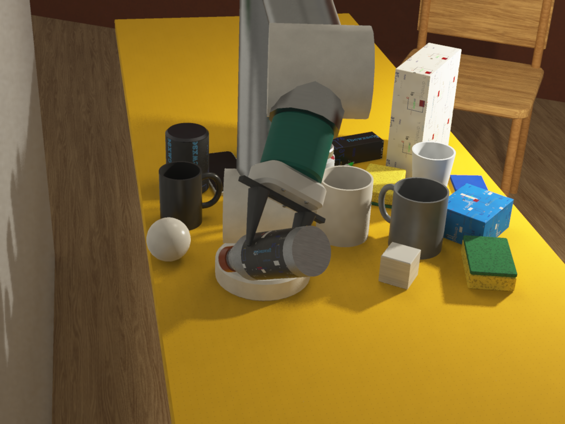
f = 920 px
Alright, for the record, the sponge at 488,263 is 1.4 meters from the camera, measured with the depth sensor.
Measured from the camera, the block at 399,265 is 1.4 meters away.
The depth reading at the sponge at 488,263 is 1.4 meters.
